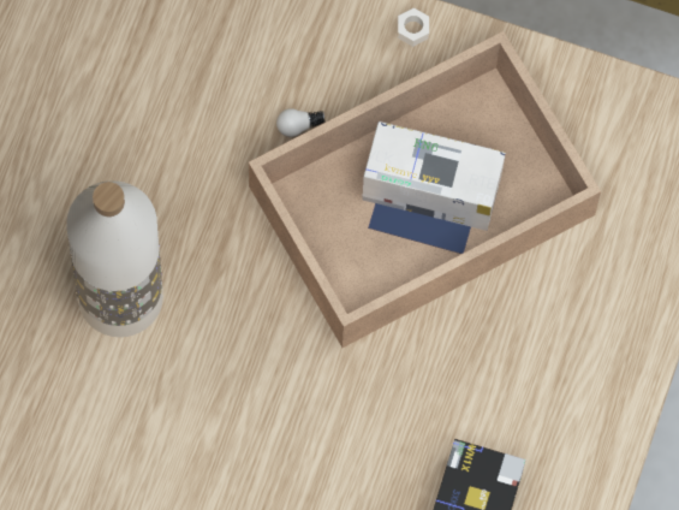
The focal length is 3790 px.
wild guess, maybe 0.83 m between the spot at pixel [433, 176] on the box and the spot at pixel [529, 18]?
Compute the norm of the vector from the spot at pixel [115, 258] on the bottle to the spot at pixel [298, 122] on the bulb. roughly 0.36 m
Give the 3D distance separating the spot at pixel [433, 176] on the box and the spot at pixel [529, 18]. roughly 0.91 m
